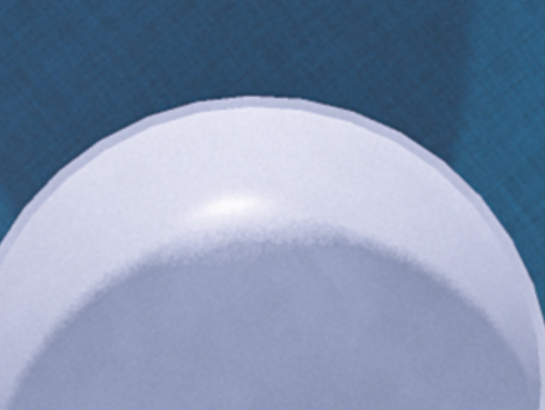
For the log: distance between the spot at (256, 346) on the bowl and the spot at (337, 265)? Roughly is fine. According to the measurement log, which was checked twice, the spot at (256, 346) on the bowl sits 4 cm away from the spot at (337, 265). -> 4 cm
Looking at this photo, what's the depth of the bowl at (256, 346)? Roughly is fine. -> 31 cm
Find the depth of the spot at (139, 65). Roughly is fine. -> 30 cm
